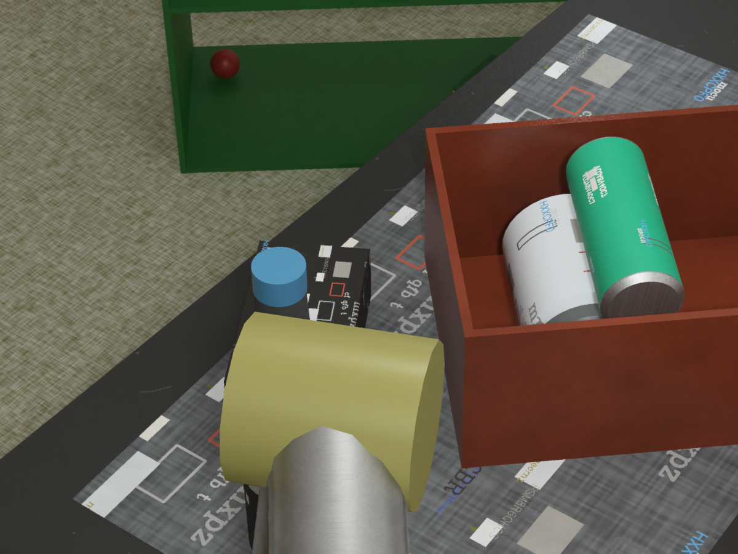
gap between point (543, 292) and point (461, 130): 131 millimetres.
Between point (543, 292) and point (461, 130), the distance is 131 millimetres.
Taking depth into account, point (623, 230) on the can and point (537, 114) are 317 millimetres apart.
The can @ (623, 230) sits 1218 millimetres from the camera.
